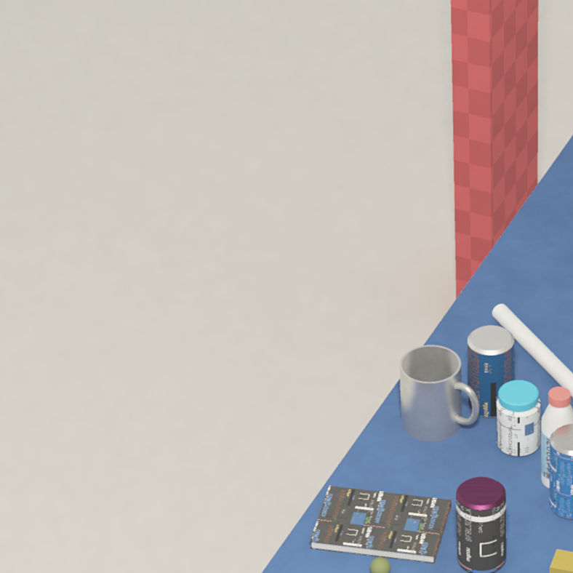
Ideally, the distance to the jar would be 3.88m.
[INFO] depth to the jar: 4.03m
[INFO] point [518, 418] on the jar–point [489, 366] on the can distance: 0.1m
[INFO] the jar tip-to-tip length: 0.11m
